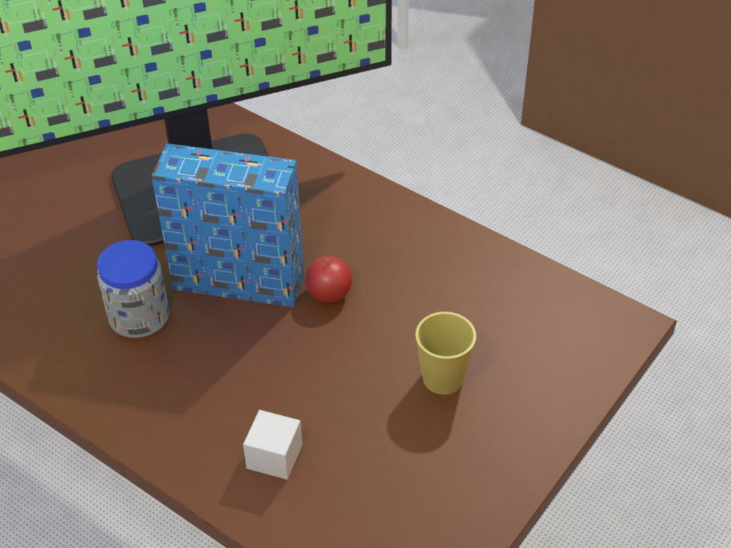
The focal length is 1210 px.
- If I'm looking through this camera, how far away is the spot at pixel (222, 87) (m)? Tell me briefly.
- Roughly 1.57 m.
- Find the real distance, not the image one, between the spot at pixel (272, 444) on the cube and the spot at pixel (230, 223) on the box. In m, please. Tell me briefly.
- 0.28 m
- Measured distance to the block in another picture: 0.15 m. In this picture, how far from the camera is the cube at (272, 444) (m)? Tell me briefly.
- Roughly 1.34 m.
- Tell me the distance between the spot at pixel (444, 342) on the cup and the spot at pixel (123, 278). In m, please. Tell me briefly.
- About 0.39 m.
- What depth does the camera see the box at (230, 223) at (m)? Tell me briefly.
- Approximately 1.45 m.
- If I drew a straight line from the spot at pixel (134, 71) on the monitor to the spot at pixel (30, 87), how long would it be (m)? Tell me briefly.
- The distance is about 0.13 m.
